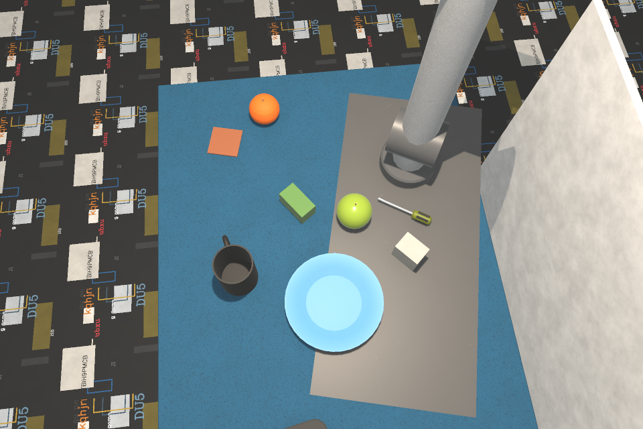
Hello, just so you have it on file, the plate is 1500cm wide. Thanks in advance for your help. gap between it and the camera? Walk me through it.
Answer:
1500cm can't be right, so I'll go by the picture.
Real size ~ 19.8 cm
Opposite edges: (284, 302), (383, 302)
Apparent size = 383 - 284 = 99 px
Focal length ~ 520 px
Distance = focal length * real size / apparent size = 520 * 19.8 / 99 = 104.0 cm
